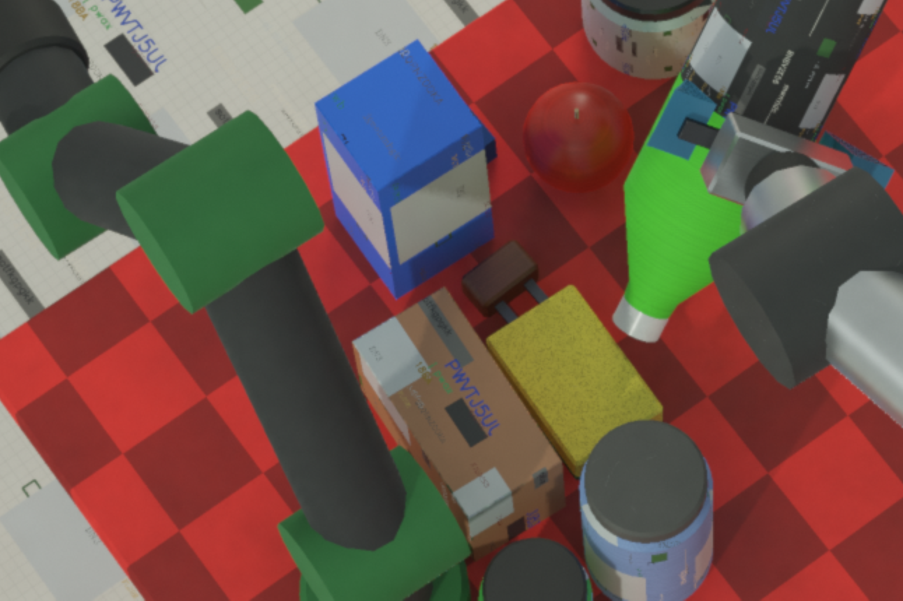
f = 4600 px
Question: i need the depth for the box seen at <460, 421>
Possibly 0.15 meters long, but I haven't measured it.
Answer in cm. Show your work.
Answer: Real size ≈ 14.6 cm
Edges: (391, 318), (528, 527)
Size in the image = sqrt((528 - 391)^2 + (527 - 318)^2) = 250 px
Depth = focal length * real size / size in the image = 4600 * 14.6 / 250 = 268.6 cm
